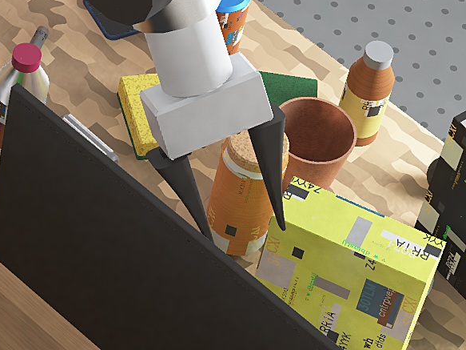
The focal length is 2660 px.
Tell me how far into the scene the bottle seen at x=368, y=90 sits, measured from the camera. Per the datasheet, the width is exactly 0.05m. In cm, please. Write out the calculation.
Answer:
True size = 5.0 cm (from the question)
Edges: (345, 86), (388, 100)
Size in the image = √((388 − 345)² + (100 − 86)²) = 45 px
Depth = focal length × true size ÷ size in the image = 2660 × 5.0 ÷ 45 = 295.6 cm
